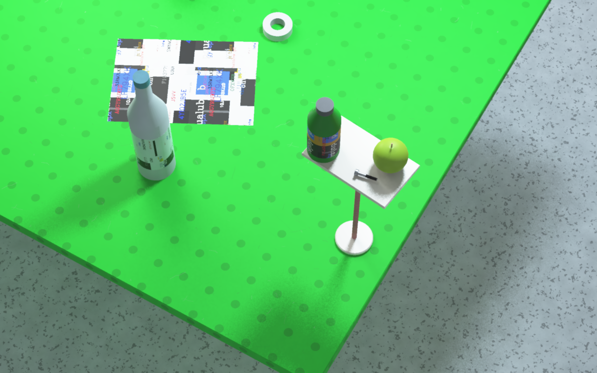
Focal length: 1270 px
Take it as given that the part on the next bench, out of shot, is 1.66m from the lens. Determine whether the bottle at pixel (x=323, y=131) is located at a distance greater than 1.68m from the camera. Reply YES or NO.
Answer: YES.
